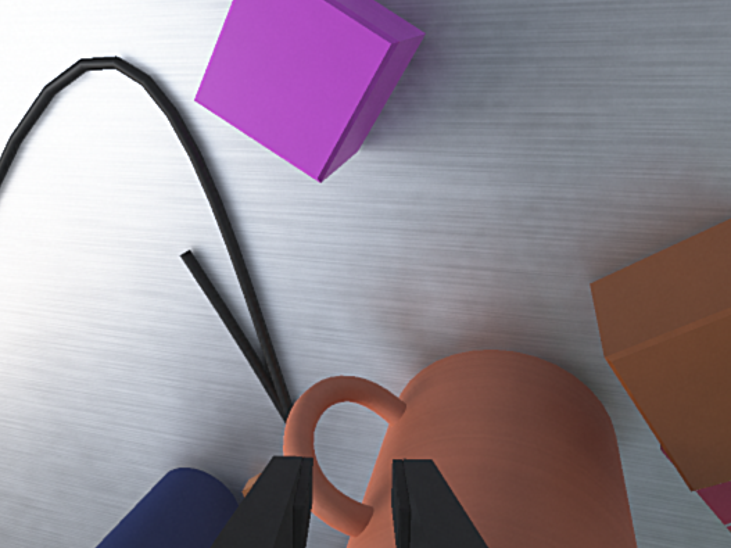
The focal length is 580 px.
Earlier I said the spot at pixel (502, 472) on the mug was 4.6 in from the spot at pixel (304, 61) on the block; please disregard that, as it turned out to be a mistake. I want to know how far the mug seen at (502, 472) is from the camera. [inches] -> The mug seen at (502, 472) sits about 6.7 in away.
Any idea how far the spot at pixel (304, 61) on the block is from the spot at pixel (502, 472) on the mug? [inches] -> Roughly 5 in.
